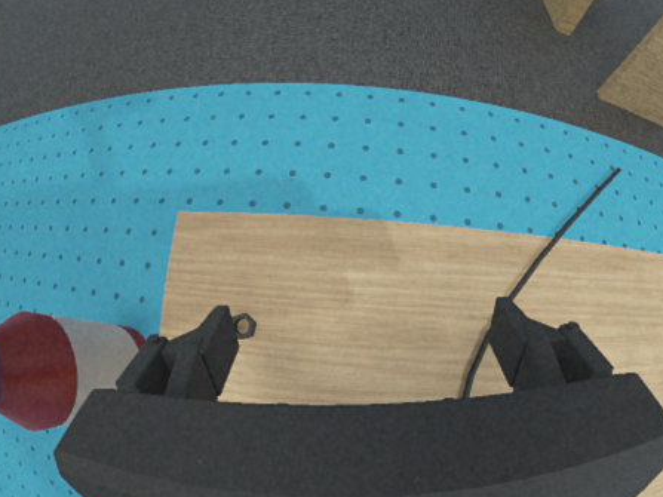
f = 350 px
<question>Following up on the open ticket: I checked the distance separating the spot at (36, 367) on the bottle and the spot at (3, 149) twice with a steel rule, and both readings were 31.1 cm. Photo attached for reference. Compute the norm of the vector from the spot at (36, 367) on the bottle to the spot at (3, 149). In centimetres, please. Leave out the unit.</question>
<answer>31.1</answer>
